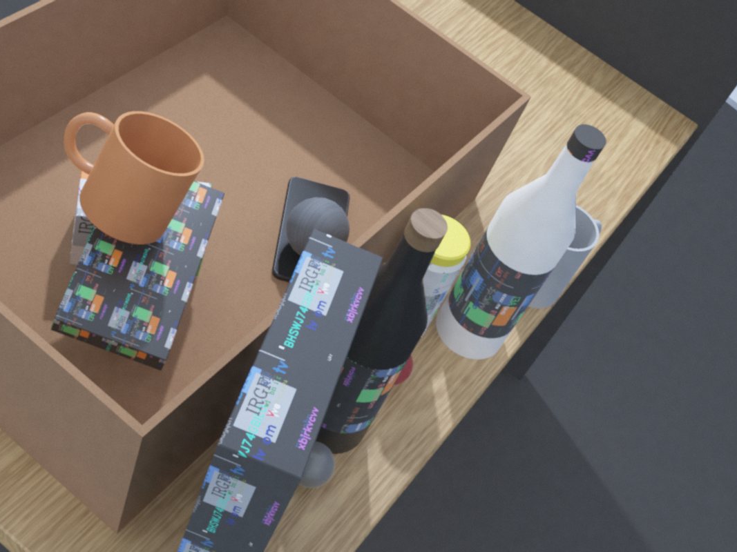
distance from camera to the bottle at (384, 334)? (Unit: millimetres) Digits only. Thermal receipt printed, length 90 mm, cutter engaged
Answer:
912
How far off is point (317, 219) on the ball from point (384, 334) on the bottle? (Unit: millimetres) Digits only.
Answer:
255
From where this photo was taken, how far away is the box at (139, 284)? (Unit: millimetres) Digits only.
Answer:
993
